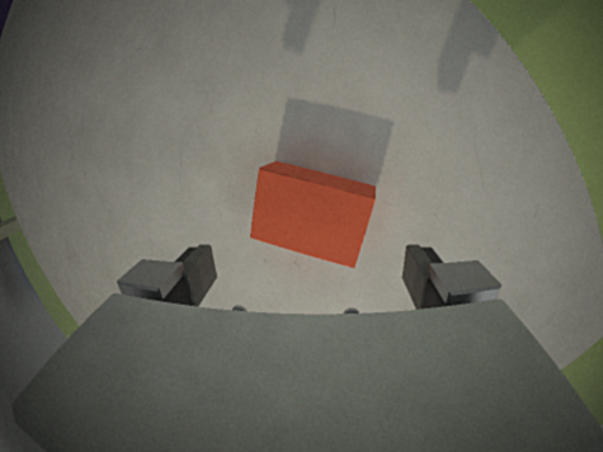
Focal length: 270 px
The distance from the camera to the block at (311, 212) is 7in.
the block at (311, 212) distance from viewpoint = 7in
